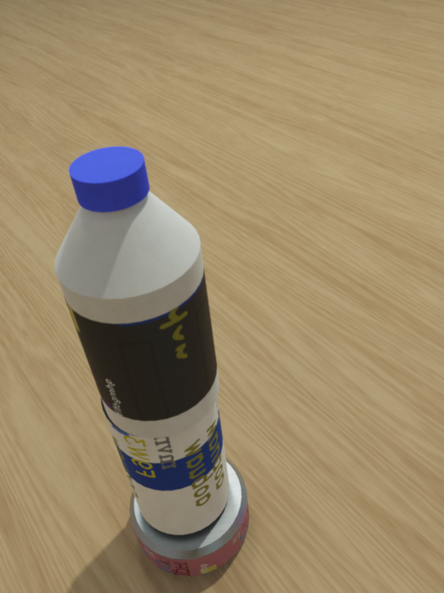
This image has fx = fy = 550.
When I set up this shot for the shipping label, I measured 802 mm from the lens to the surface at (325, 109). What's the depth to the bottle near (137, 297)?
The depth is 188 mm.
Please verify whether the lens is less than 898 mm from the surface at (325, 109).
Yes.
